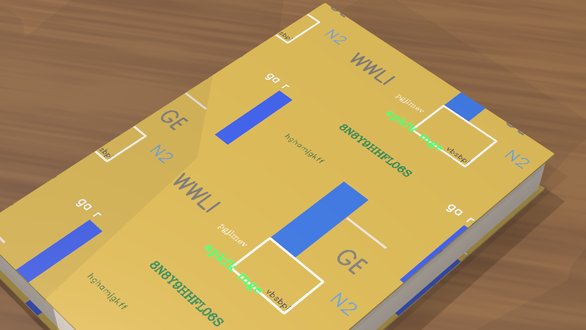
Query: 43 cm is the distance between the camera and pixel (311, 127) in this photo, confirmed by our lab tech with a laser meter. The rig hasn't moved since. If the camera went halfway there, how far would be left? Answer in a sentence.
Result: That would be 21.5 cm.
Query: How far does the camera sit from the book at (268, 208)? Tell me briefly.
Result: 40.3 cm.
